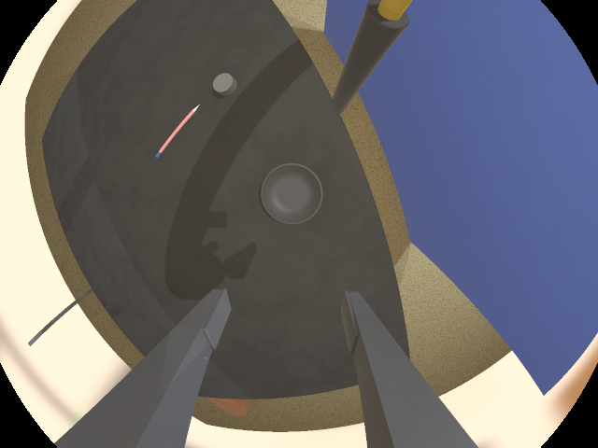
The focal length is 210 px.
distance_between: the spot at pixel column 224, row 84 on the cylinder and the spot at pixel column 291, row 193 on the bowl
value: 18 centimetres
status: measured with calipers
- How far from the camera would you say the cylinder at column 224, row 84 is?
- About 21.7 centimetres
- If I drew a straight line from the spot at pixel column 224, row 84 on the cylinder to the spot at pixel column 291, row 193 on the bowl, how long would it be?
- 18 centimetres
